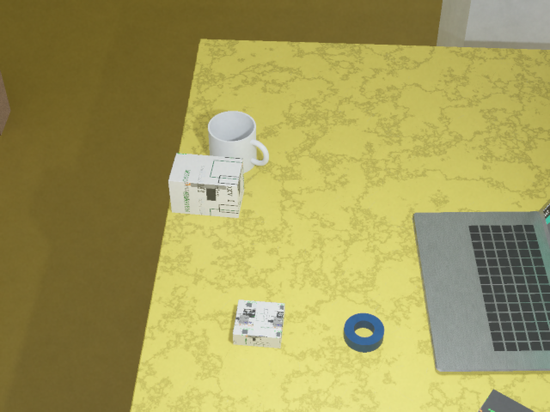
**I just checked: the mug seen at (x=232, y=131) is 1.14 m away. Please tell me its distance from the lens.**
1.14 m

